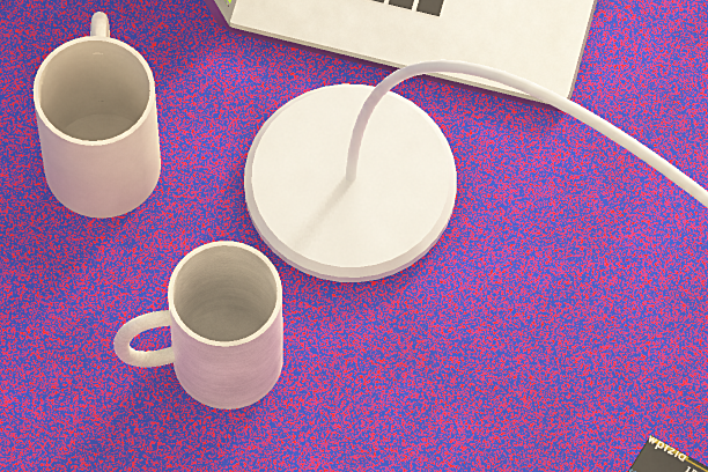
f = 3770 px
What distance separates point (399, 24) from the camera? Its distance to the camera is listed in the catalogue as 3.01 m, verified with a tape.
That's given as 3.01 m.
